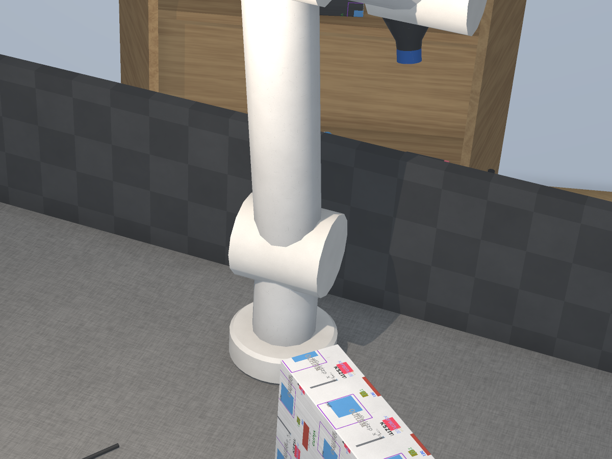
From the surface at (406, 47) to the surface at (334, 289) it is 30cm.
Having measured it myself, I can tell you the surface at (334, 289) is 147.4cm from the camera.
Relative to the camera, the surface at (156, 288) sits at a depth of 147cm.
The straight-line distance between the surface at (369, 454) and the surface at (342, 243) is 34.8cm.
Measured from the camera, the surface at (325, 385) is 108.4cm away.
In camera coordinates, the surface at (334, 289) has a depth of 147.4cm.
